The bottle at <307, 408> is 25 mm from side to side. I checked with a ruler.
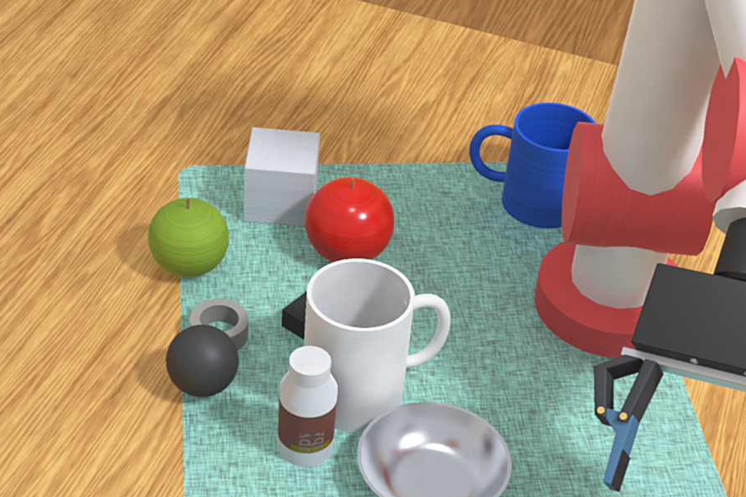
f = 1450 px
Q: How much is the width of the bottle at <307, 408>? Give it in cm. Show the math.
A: True size = 2.5 cm (given)
Answer: 2.5 cm
